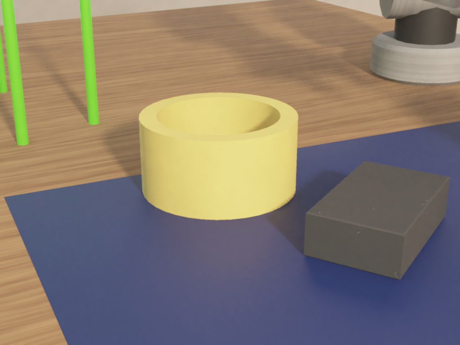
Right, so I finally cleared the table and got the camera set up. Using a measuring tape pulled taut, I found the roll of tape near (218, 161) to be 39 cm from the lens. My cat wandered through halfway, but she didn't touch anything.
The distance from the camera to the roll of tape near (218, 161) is 39 cm.
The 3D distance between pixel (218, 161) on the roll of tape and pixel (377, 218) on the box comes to 9 cm.
